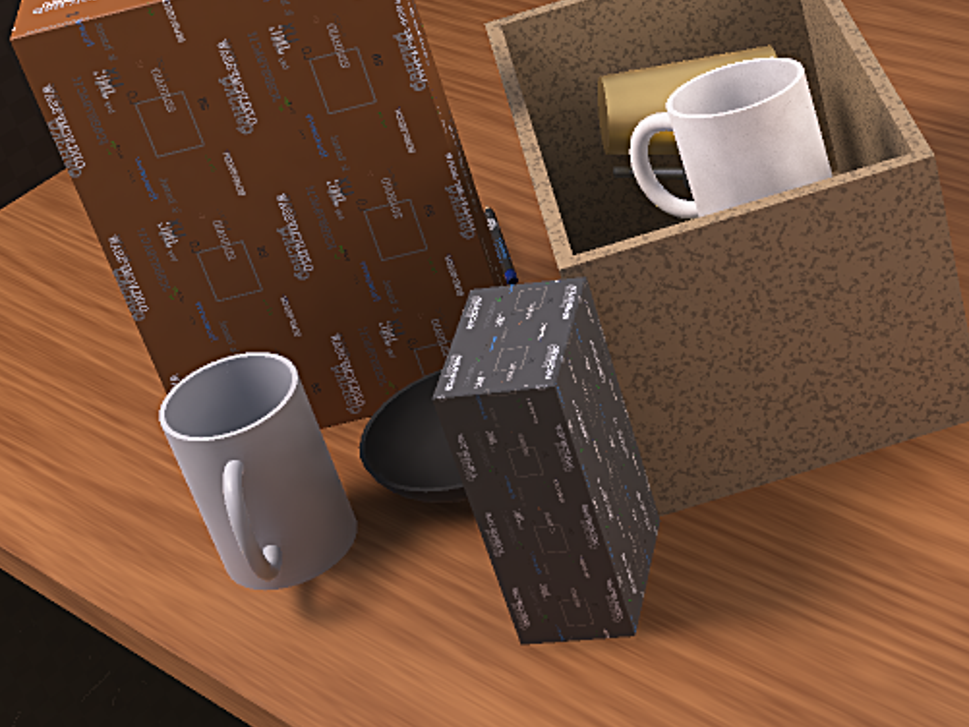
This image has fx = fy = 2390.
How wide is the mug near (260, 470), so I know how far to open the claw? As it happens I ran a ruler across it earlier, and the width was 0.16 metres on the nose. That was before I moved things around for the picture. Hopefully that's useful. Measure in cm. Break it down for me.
Real size ≈ 16.0 cm (as stated)
No estimate is needed, so the answer is 16.0 cm.
